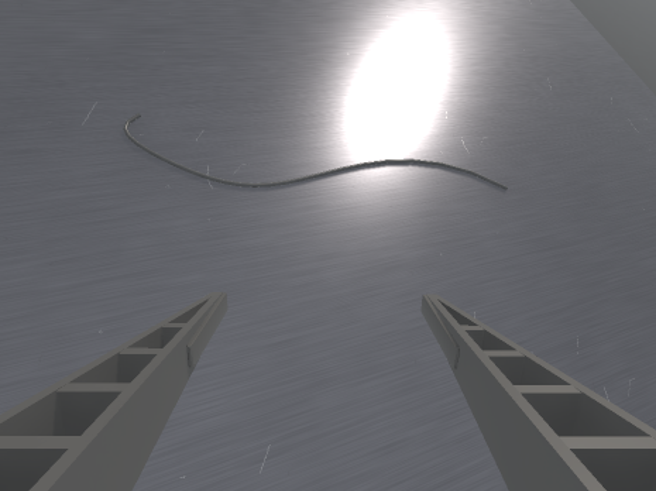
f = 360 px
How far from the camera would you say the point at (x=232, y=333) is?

21.5 cm

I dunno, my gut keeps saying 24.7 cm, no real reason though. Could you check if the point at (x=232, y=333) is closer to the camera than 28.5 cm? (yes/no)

yes

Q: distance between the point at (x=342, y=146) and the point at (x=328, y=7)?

19.4 cm

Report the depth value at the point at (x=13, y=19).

29.7 cm

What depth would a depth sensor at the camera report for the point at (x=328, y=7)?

38.6 cm

